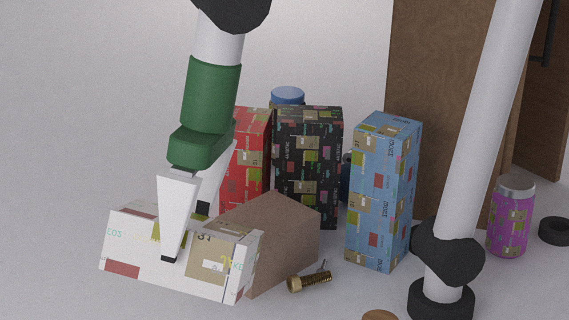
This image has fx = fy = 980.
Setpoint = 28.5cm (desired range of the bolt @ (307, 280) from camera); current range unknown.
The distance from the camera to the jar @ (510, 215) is 139cm.
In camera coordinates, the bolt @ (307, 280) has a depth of 133.4cm.
